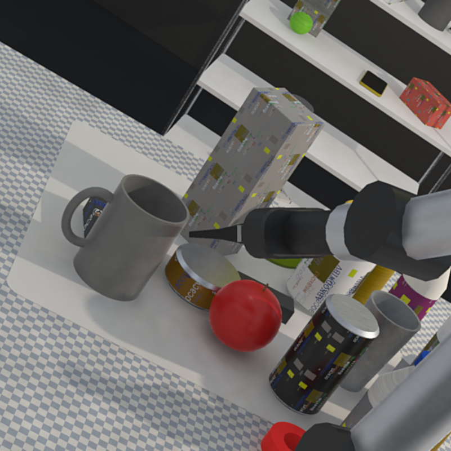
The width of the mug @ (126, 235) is 0.11 m.
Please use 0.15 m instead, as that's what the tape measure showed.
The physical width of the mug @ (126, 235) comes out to 0.15 m.
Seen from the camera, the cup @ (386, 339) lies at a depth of 1.79 m.
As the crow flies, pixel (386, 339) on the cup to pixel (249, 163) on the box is 0.34 m.
